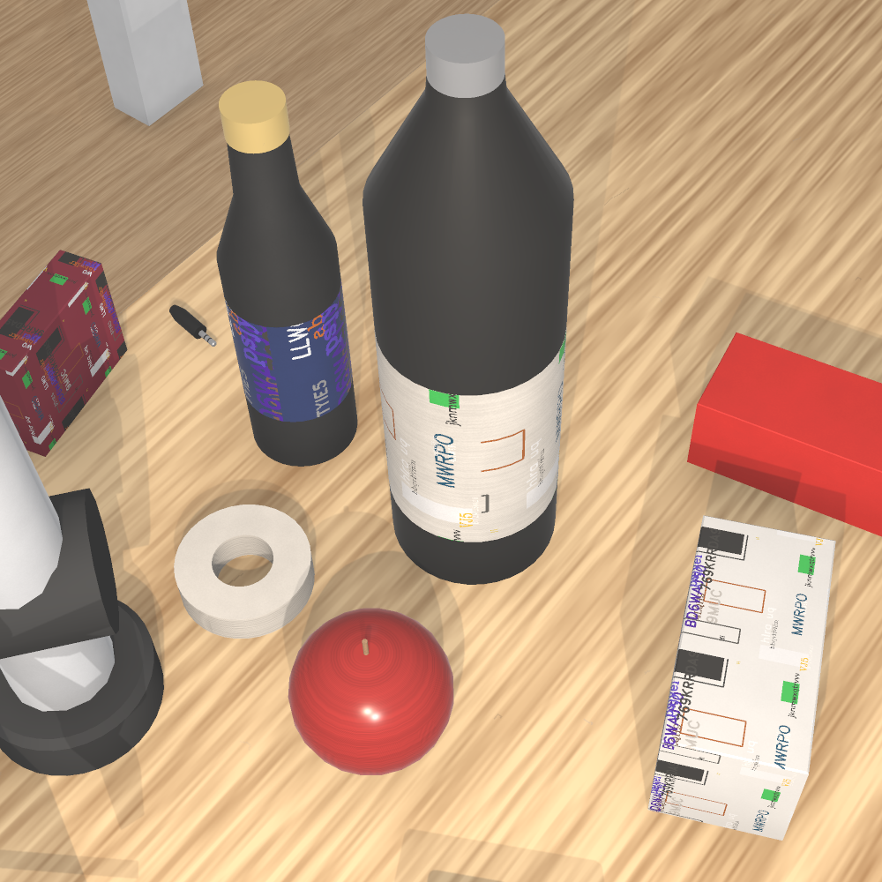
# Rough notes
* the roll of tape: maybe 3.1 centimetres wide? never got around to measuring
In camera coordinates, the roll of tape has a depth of 73.8 centimetres.
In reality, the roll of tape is 6.9 centimetres wide.
